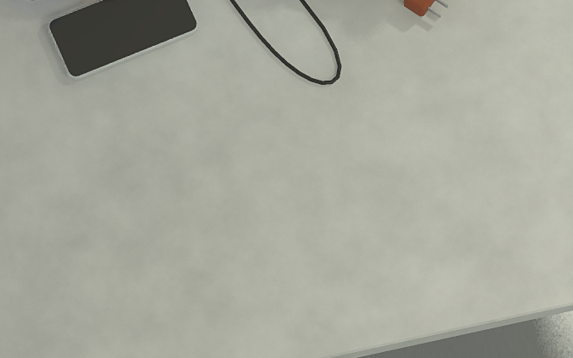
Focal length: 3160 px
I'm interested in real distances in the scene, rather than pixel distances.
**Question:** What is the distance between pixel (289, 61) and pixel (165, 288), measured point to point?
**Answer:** 0.27 metres

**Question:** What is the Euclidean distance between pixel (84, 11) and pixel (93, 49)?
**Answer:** 0.04 metres

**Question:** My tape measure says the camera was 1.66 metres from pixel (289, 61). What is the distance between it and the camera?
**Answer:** 1.66 metres

